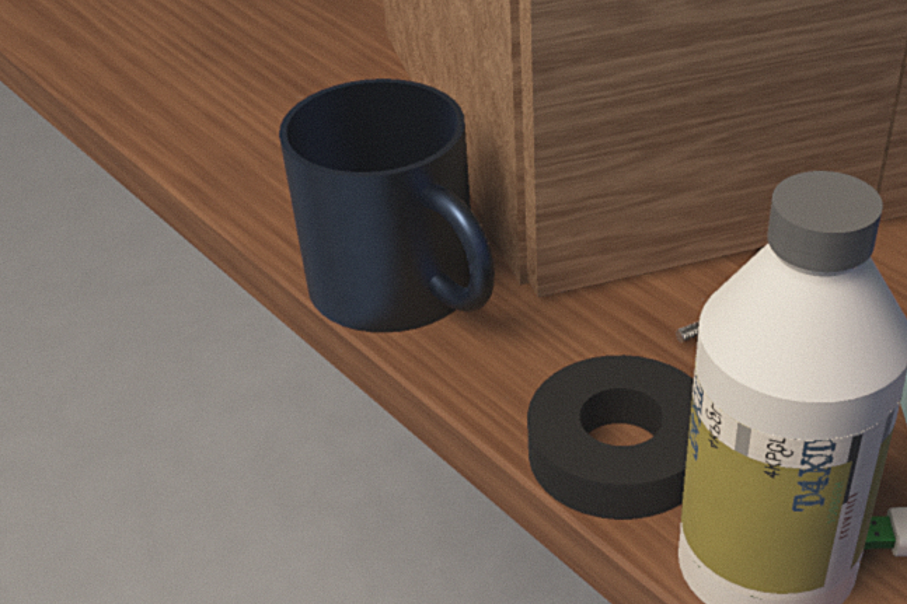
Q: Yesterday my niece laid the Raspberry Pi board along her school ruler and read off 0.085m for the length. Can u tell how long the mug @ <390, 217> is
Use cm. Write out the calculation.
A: Distance from the camera ≈ 54.9 cm
Edge pixels: (361, 81), (411, 328)
Span in pixels = √((411 - 361)² + (328 - 81)²) = 252 px
Focal length ≈ 1280 px
Actual span = distance from the camera × span in pixels / focal length = 54.9 × 252 / 1280 = 10.8 cm
